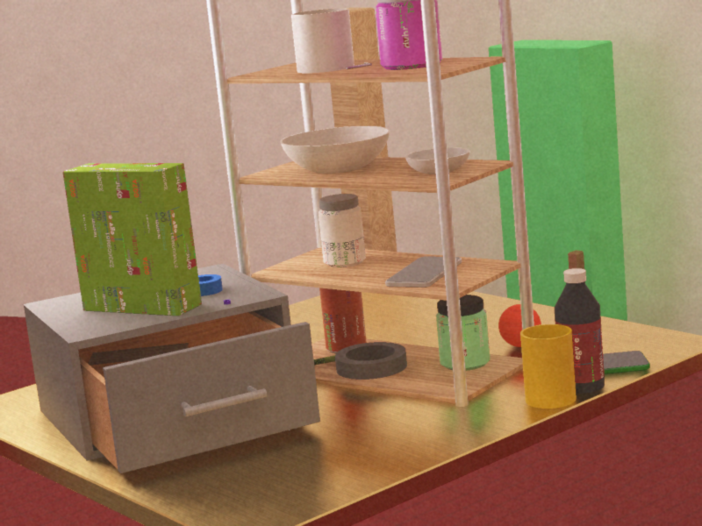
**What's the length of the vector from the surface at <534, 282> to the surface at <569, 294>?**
209 centimeters

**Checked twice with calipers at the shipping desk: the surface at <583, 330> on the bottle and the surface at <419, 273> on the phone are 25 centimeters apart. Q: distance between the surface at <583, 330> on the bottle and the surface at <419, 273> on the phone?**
25 centimeters

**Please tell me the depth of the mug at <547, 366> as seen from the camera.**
193 centimeters

